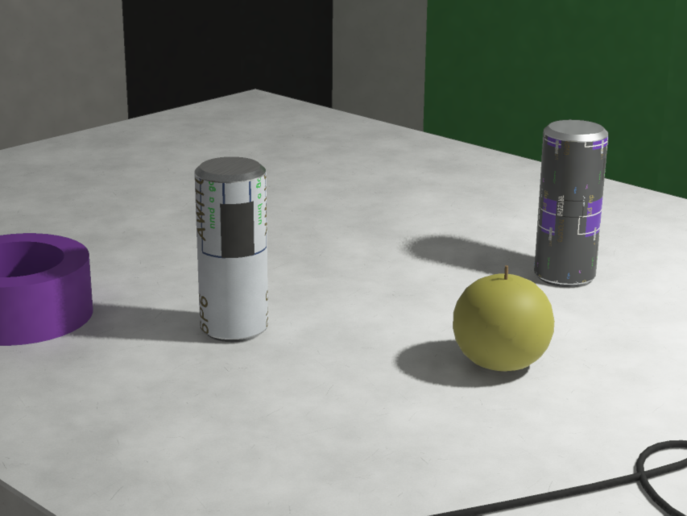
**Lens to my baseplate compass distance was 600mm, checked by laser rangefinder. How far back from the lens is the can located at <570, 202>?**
1063mm

